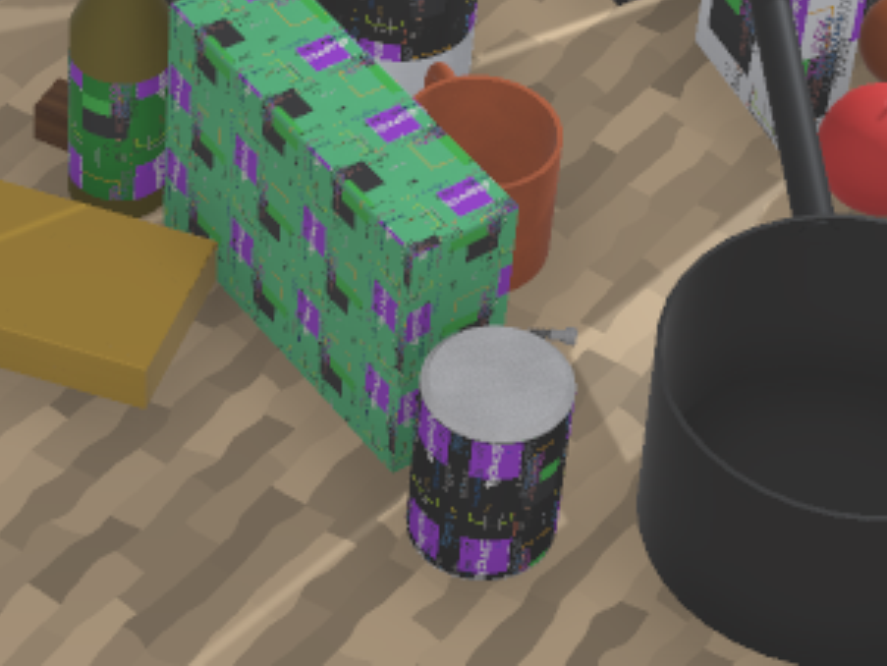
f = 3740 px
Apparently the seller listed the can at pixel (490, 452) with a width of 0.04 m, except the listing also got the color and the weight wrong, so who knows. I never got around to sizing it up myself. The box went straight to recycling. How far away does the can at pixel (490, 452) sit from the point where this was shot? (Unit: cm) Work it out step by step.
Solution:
True size: about 7.2 cm
Opposite edges: (412, 446), (565, 461)
Apparent size = sqrt((565 - 412)^2 + (461 - 446)^2) = 154 px
Depth = focal length * true size / apparent size = 3740 * 7.2 / 154 = 174.9 cm
